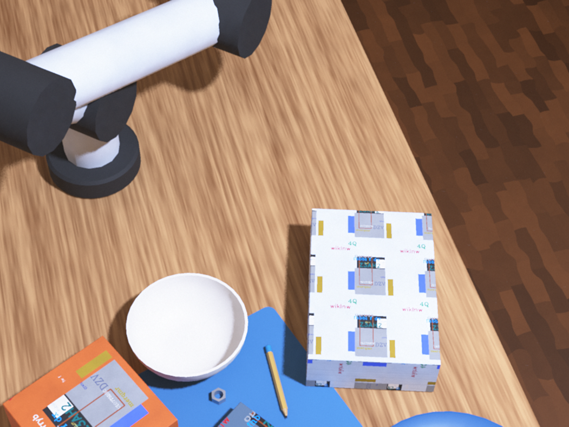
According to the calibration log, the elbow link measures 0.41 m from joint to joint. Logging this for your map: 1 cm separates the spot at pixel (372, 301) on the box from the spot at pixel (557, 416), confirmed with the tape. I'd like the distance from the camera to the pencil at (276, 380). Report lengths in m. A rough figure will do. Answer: 1.3 m
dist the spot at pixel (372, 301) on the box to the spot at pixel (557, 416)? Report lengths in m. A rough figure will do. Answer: That 1 cm doesn't fit this picture. I'd estimate 1 m.
